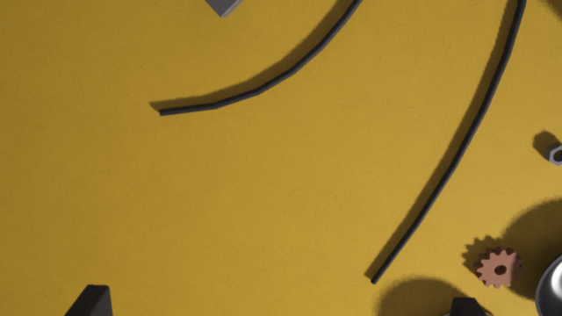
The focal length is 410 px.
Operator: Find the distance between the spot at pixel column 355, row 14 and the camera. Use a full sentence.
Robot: The range from the camera to the spot at pixel column 355, row 14 is 0.318 m.
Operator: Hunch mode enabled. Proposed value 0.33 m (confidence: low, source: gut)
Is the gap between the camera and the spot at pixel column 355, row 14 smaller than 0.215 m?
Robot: Nope
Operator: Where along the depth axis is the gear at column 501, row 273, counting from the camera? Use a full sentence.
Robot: The gear at column 501, row 273 is at a depth of 0.384 m.
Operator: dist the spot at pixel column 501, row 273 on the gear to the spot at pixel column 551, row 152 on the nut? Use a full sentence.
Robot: The Euclidean distance from the spot at pixel column 501, row 273 on the gear to the spot at pixel column 551, row 152 on the nut measures 0.122 m.
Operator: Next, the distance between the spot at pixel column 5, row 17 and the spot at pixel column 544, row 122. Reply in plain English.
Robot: Straight-line distance, the spot at pixel column 5, row 17 to the spot at pixel column 544, row 122: 0.448 m.
